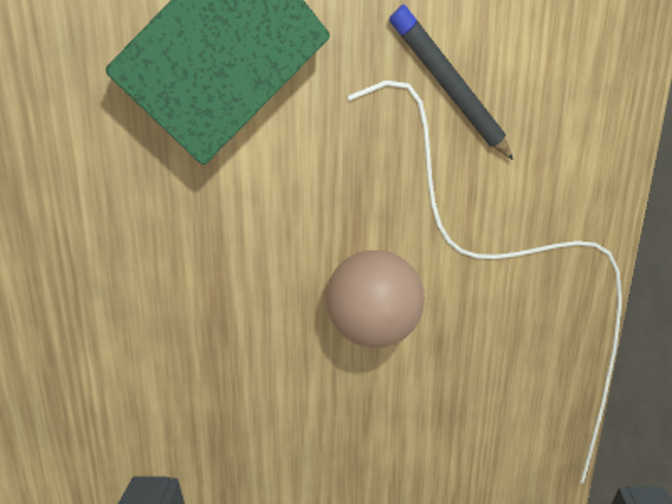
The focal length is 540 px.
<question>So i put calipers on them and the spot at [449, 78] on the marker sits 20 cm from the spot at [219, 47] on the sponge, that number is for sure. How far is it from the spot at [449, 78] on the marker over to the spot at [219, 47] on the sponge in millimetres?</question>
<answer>200 mm.</answer>
